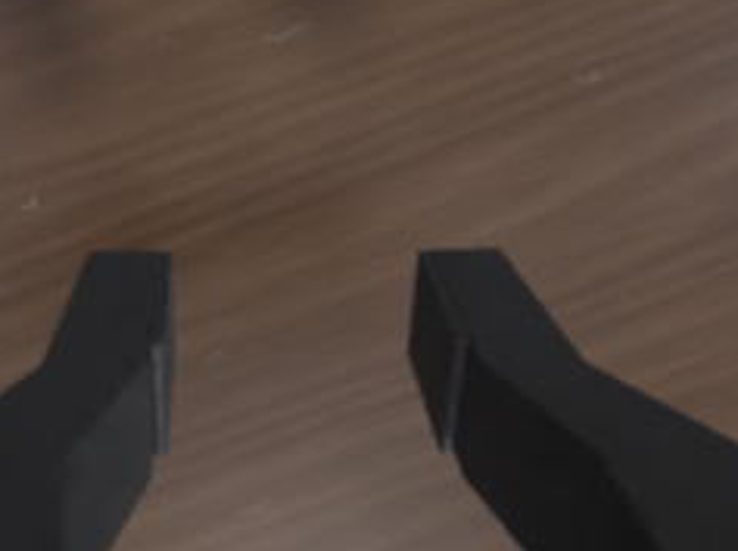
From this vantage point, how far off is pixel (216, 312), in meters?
0.142 m
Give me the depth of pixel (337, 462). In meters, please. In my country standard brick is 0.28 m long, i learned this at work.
0.155 m
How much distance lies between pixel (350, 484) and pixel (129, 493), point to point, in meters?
0.069 m
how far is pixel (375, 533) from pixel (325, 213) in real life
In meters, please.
0.059 m
